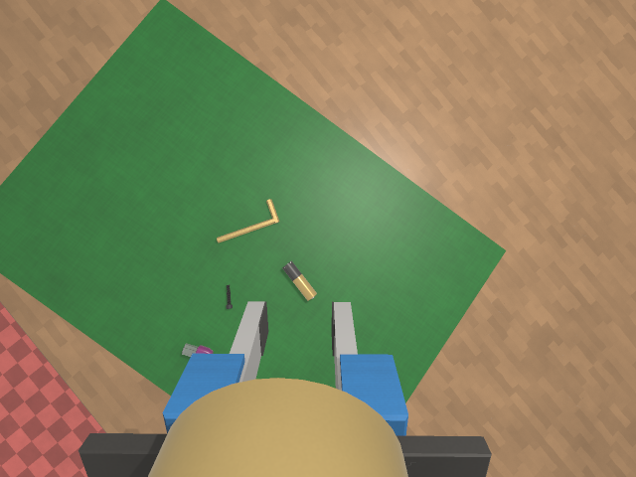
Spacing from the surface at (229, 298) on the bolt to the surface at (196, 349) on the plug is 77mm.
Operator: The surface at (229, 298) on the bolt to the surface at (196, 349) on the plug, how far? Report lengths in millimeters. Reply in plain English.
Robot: No need to estimate: it's 77mm.
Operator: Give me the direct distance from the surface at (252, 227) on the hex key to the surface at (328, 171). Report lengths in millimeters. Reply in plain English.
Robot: I get 134mm.
